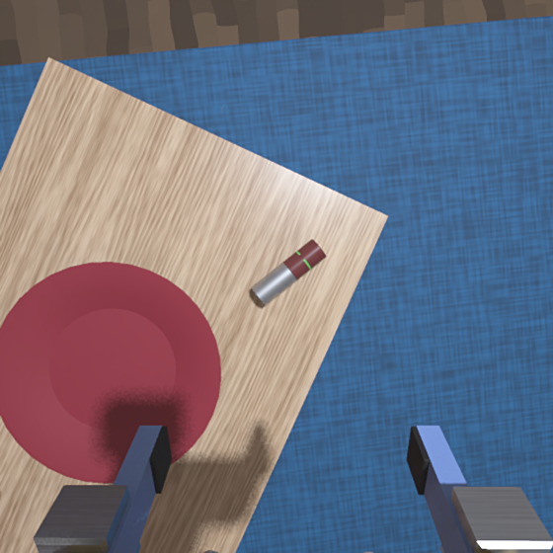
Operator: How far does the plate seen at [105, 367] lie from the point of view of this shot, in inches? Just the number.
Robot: 14.5
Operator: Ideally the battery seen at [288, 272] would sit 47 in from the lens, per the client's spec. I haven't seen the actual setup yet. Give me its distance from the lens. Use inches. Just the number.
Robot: 14
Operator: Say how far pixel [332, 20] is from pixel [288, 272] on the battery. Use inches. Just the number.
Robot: 38.5
